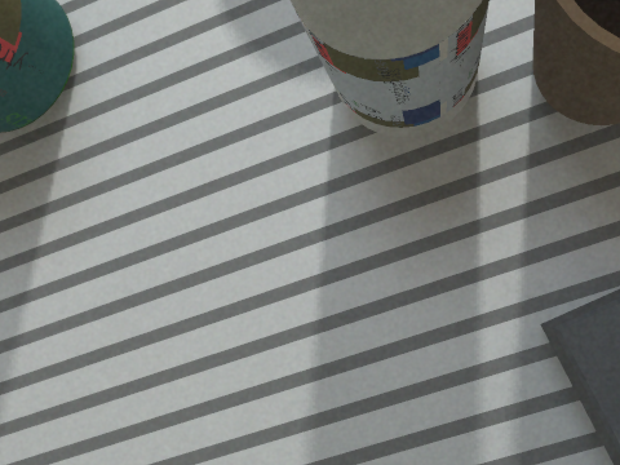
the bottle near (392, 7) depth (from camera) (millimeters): 147
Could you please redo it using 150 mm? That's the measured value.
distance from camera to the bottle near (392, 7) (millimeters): 150
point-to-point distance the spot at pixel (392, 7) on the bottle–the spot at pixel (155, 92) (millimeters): 152
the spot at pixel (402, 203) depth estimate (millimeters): 254
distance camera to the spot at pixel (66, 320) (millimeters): 276
